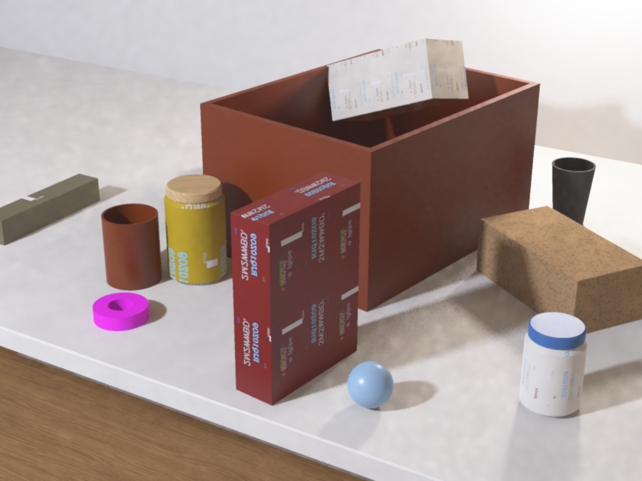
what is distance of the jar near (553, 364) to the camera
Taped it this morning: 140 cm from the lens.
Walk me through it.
Depth ≈ 140.0 cm (your figure)
So the depth is 140.0 cm.
